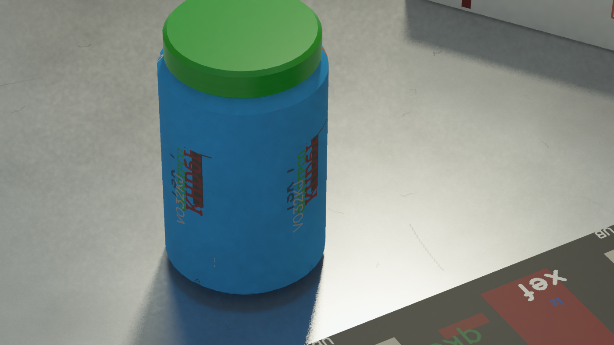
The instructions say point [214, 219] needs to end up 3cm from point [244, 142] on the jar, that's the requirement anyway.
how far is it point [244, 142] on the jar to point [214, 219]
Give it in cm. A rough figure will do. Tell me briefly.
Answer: Straight-line distance, point [244, 142] on the jar to point [214, 219]: 5cm.
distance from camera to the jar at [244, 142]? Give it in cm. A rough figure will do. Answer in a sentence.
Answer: The jar at [244, 142] is at a depth of 89cm.
